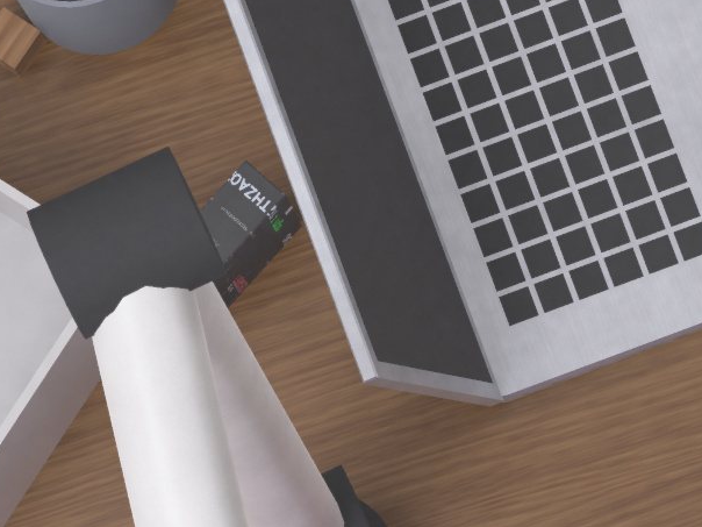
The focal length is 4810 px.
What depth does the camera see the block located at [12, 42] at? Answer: 2.49 metres
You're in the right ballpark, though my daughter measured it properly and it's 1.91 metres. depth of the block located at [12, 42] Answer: 1.91 metres
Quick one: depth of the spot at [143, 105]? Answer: 1.92 metres
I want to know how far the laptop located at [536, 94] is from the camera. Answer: 1.9 metres
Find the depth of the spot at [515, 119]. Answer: 1.9 metres
